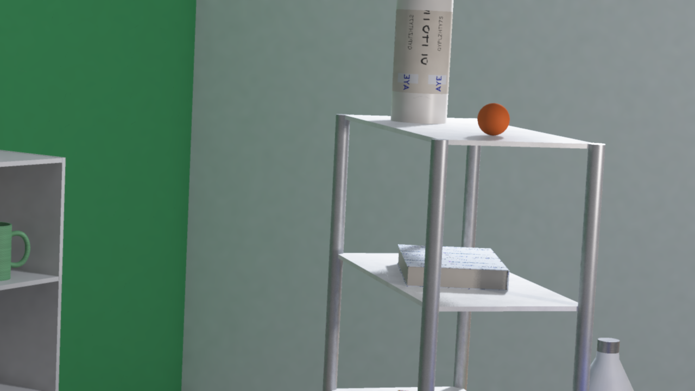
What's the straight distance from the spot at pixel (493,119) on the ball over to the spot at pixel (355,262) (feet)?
1.1
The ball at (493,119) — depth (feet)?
6.4
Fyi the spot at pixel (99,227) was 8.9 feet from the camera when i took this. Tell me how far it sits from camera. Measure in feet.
8.9
